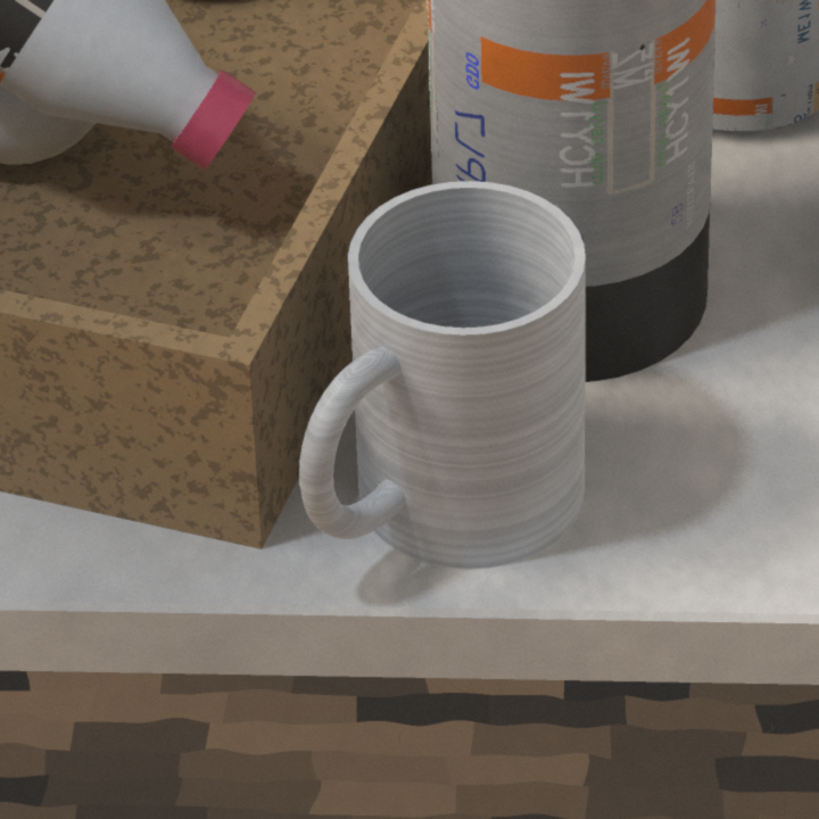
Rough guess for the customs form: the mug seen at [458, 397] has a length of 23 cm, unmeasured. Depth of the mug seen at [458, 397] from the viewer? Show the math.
True size ≈ 11.5 cm
Opposite edges: (441, 565), (443, 183)
Size in the image = √((443 - 441)² + (565 - 183)²) = 382 px
Focal length ≈ 4360 px
Distance from the camera = focal length · true size / size in the image = 4360 · 11.5 / 382 = 131.3 cm
